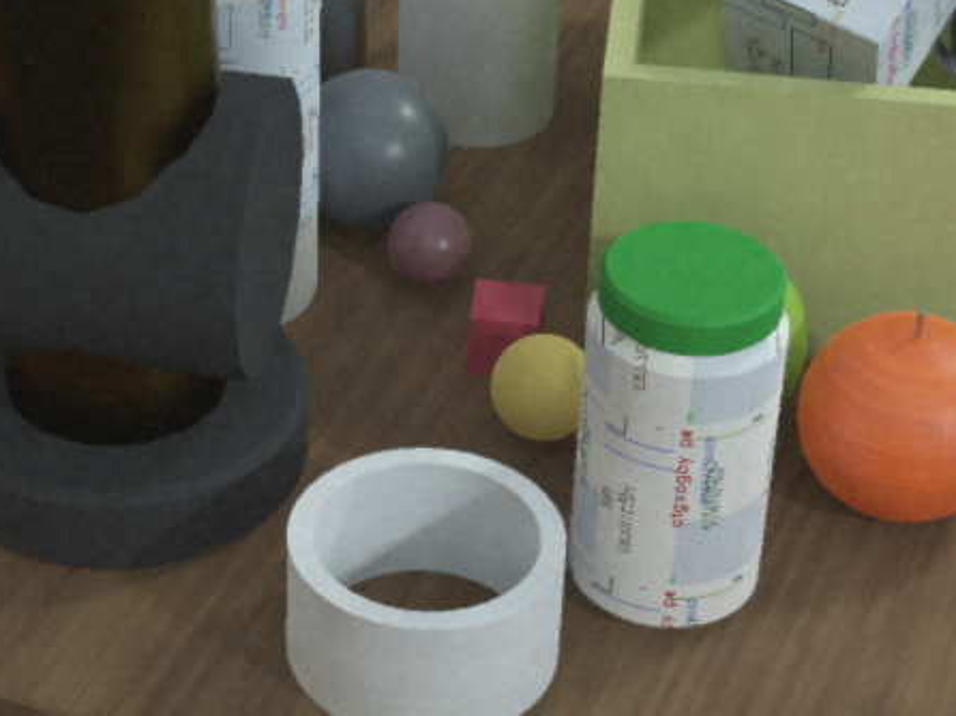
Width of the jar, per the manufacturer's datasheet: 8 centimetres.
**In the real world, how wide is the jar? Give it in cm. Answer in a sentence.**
In reality, the jar is 8 centimetres wide.

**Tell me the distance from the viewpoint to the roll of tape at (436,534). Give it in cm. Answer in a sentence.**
The distance between the lens and the roll of tape at (436,534) is 116 centimetres.

